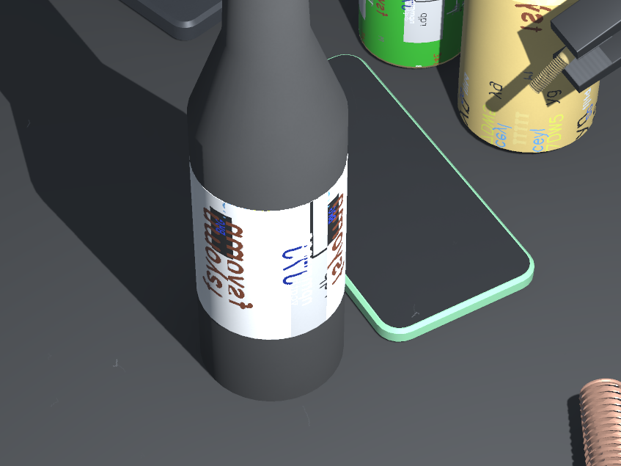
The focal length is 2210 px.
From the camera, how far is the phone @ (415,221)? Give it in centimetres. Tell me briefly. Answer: 95.9 centimetres.
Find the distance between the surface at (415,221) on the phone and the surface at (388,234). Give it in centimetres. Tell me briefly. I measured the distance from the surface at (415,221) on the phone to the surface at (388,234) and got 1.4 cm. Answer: 1.4 centimetres, going by the figure you gave.
